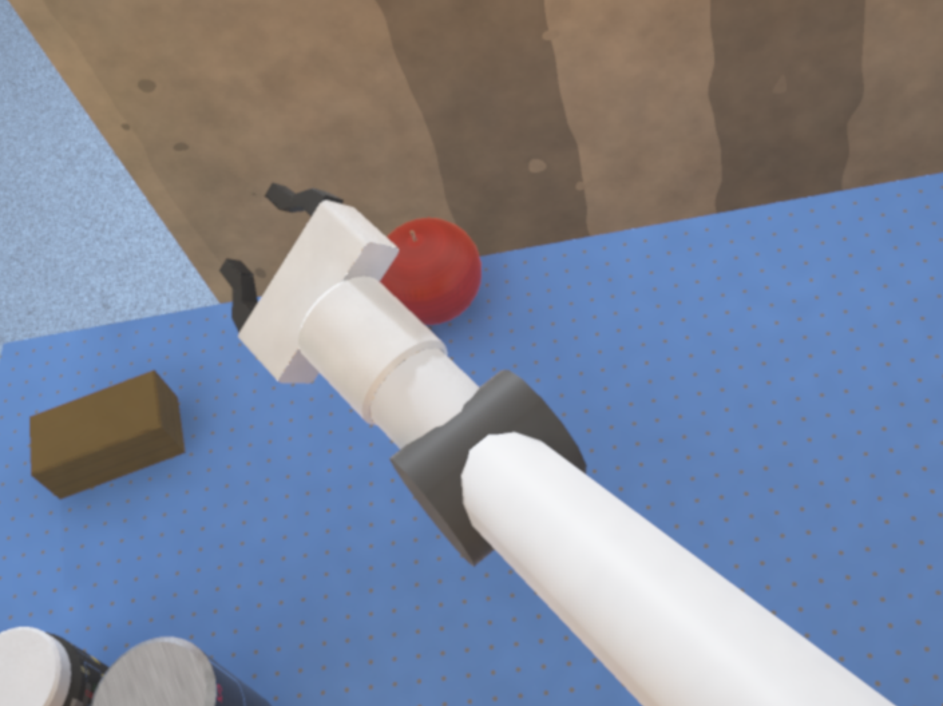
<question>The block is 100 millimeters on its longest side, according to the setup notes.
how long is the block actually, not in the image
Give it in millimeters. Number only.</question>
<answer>100</answer>
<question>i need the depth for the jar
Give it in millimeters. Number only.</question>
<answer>532</answer>
